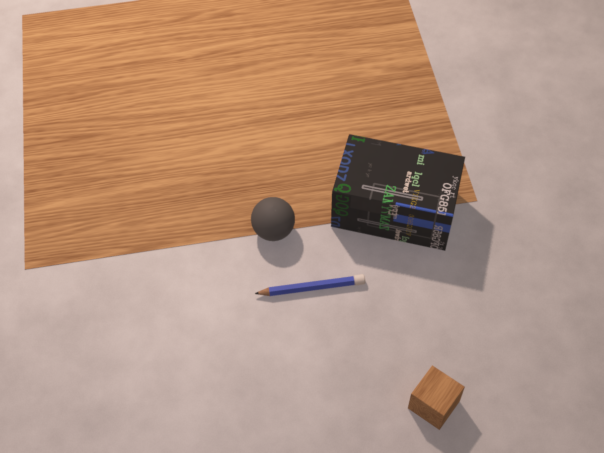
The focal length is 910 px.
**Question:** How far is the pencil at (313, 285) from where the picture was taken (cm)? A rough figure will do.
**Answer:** 86 centimetres

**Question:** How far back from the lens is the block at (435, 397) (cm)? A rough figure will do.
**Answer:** 77 centimetres

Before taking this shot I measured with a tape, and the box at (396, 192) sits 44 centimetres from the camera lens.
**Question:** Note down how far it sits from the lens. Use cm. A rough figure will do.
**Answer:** 44 centimetres

